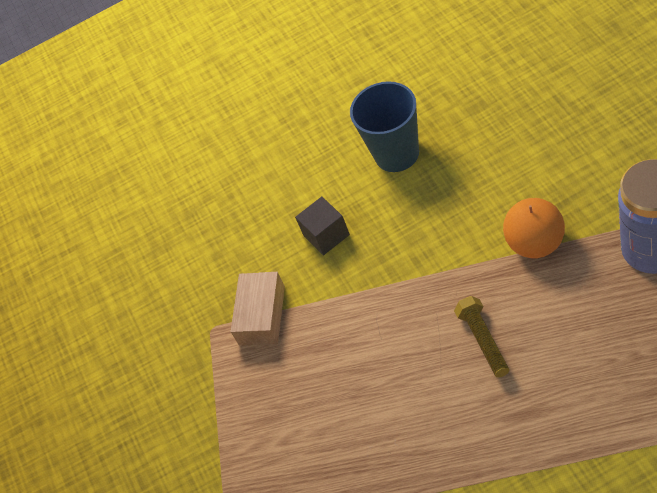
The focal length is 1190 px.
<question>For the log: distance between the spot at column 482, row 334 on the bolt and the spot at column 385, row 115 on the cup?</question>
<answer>The distance from the spot at column 482, row 334 on the bolt to the spot at column 385, row 115 on the cup is 0.297 m.</answer>
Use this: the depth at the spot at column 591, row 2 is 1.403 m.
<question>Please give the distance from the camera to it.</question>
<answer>The spot at column 591, row 2 is at a depth of 1.403 m.</answer>
